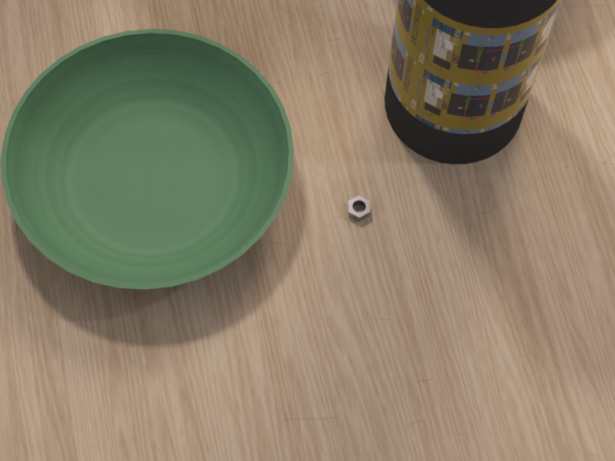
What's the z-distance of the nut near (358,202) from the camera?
The range from the camera to the nut near (358,202) is 0.811 m.
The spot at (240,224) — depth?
The camera sees the spot at (240,224) at a depth of 0.791 m.
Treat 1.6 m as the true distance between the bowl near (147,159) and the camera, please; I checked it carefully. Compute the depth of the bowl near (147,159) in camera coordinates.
The z-distance from the camera to the bowl near (147,159) is 1.6 m.
